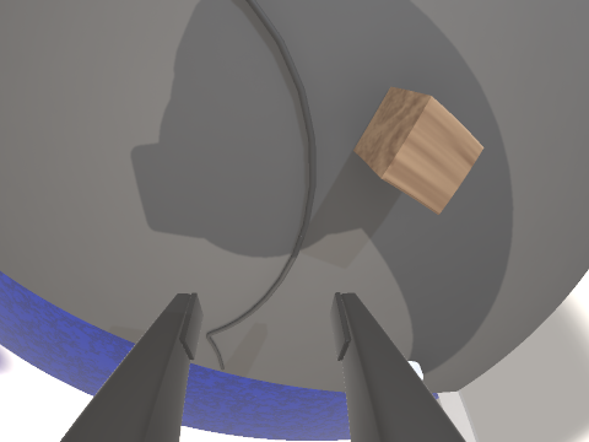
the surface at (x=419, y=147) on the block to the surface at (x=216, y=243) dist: 4.6 inches
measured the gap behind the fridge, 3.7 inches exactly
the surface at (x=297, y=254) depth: 6.1 inches
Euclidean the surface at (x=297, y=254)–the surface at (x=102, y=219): 4.8 inches
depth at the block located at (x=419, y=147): 3.6 inches
